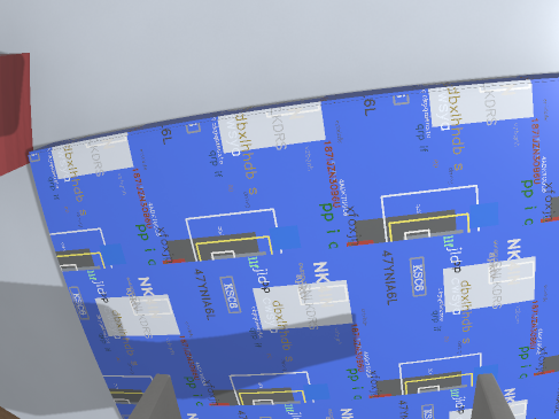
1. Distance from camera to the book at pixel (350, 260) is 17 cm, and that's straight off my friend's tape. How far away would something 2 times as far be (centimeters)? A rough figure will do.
34 cm.
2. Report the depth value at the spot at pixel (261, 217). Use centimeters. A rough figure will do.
17 cm.
